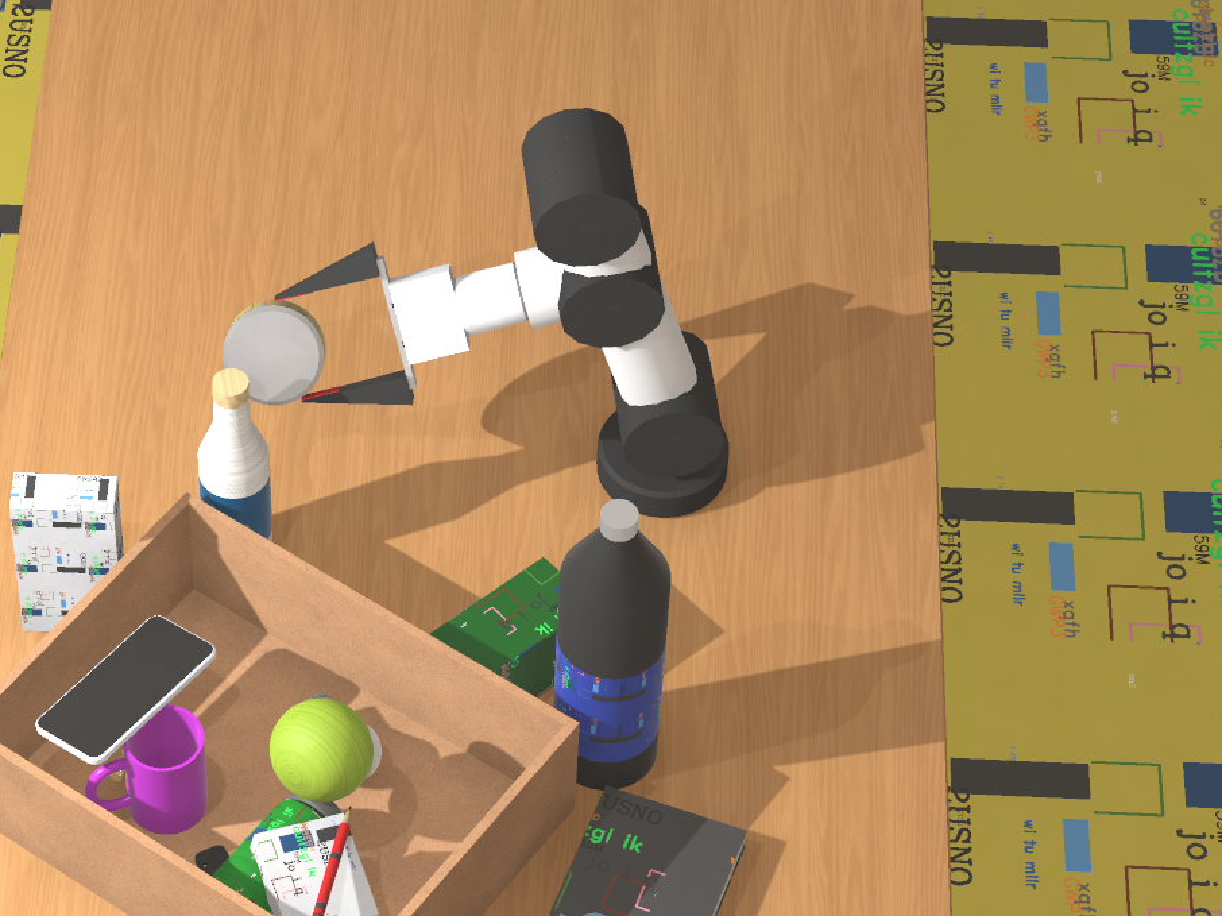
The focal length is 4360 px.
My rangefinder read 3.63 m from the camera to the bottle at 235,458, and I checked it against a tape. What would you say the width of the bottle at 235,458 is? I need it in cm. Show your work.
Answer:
Depth = 363.0 cm (given)
Edges: (199, 457), (269, 454)
Apparent size = sqrt((269 - 199)^2 + (457 - 454)^2) = 70 px
Actual size = depth * apparent size / focal length = 363.0 * 70 / 4360 = 5.8 cm
